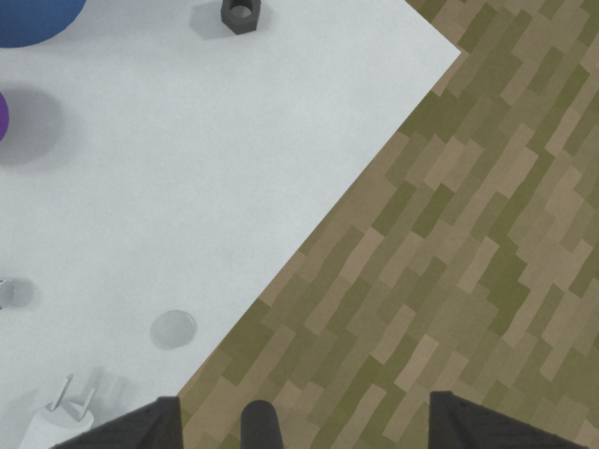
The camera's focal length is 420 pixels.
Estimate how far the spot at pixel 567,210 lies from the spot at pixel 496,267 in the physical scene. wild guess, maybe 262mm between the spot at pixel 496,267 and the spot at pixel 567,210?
About 276mm.
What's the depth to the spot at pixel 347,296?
1077mm.
